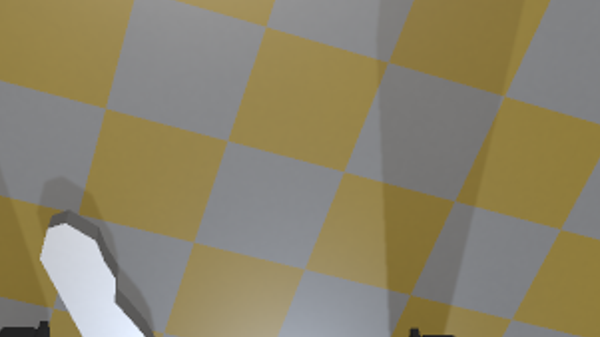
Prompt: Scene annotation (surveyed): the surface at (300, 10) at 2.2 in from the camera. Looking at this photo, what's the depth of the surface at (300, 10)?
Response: 2.2 in

